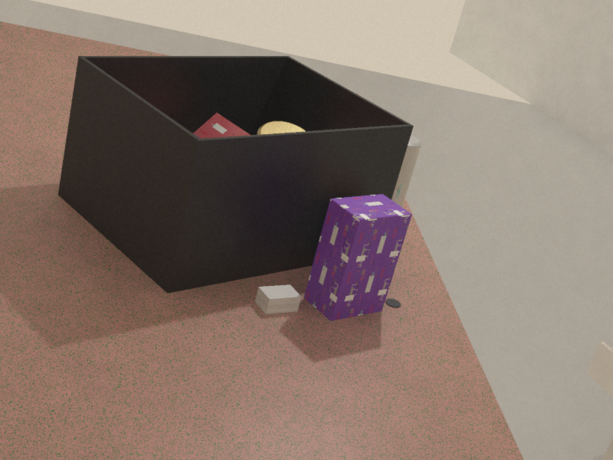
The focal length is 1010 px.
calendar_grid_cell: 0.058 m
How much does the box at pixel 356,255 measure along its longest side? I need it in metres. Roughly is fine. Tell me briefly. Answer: Along its longest axis, the box at pixel 356,255 measures 0.2 m.
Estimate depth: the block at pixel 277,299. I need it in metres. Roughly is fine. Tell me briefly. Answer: Seen from the camera, the block at pixel 277,299 lies at a depth of 1.3 m.
